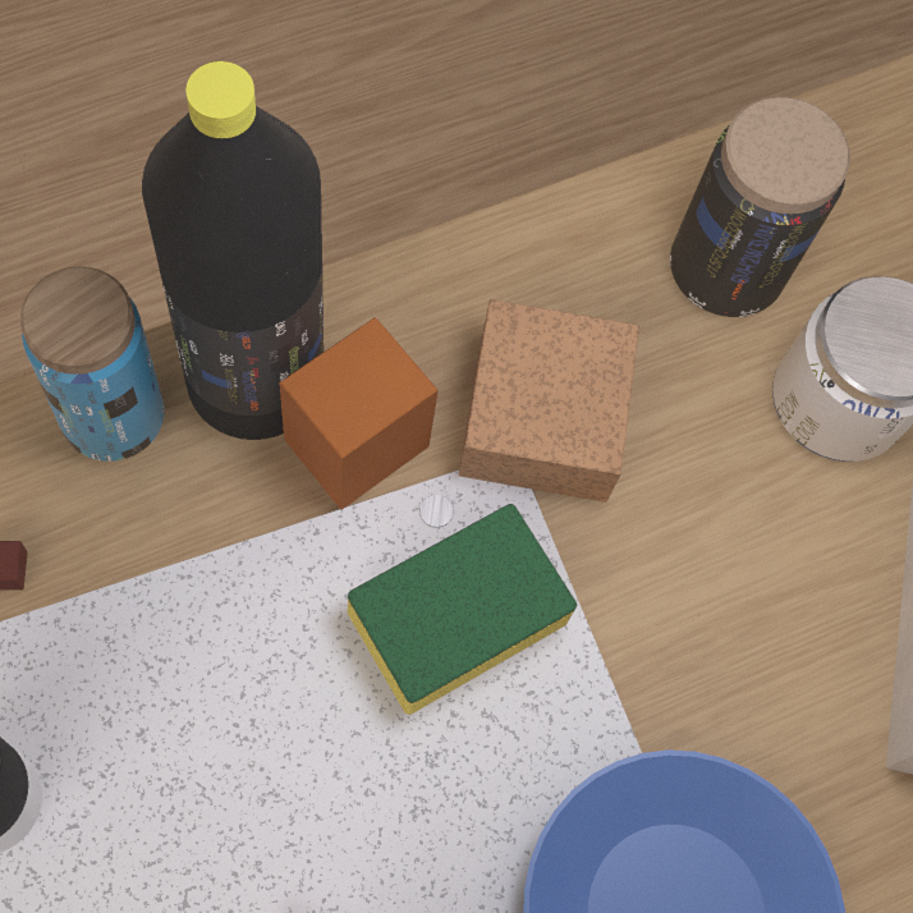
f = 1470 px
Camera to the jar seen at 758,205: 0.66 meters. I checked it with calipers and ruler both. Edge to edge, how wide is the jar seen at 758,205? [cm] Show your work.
Distance = 66.0 cm (given)
Edges: (701, 178), (814, 235)
Apparent size = √((814 - 701)² + (235 - 178)²) = 127 px
Physical size = distance × apparent size / focal length = 66.0 × 127 / 1470 = 5.7 cm
